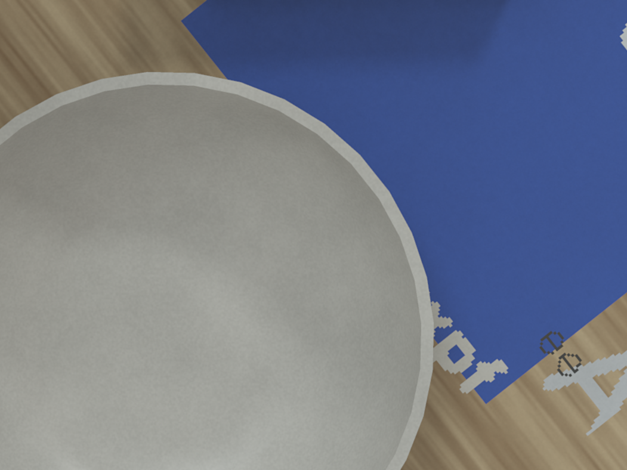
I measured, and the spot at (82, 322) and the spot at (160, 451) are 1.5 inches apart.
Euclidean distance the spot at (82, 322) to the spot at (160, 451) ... 1.5 inches.
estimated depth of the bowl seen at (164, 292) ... 34.2 inches.
